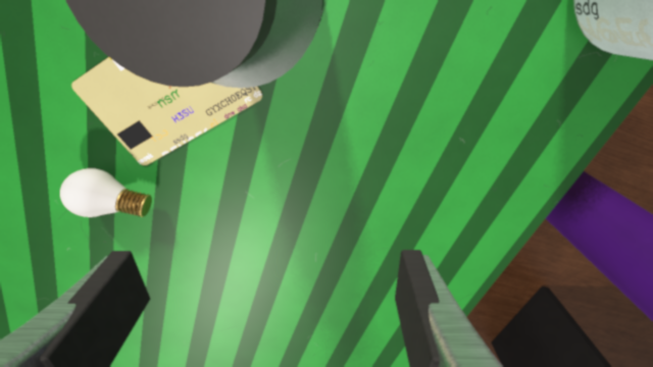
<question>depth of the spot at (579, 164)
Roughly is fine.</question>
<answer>19 centimeters.</answer>
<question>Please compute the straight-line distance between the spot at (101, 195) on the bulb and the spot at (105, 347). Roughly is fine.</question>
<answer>Estimated: 13 centimeters.</answer>
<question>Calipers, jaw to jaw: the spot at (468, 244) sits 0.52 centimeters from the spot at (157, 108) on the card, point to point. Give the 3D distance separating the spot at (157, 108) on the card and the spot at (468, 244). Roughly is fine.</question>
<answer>Roughly 21 centimeters. The 0.52 centimeters figure must have the wrong number or unit.</answer>
